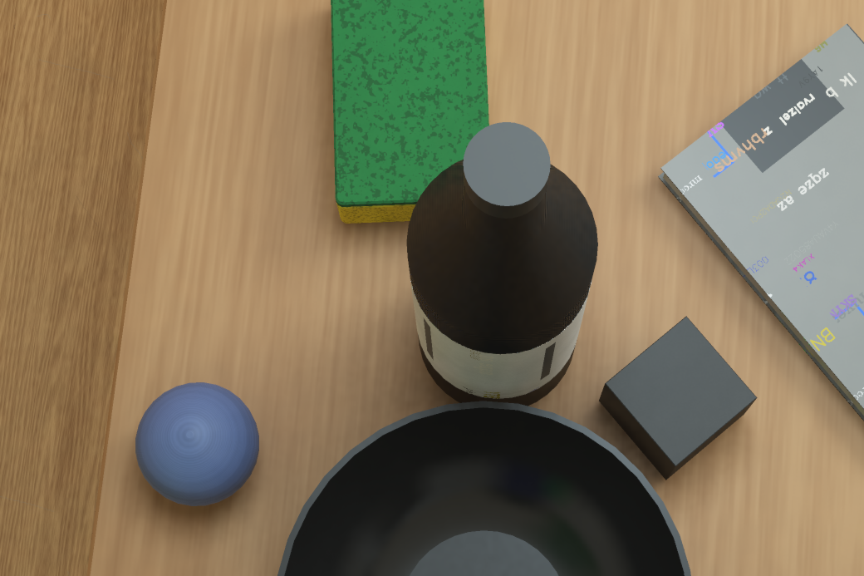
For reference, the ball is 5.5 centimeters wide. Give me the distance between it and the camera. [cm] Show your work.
Real span = 5.5 cm (given)
Edge pixels: (135, 444), (258, 444)
Span in the image = 258 − 135 = 123 px
Focal length ≈ 2090 px
Depth = focal length × real span ÷ span in the image = 2090 × 5.5 ÷ 123 = 93.5 cm
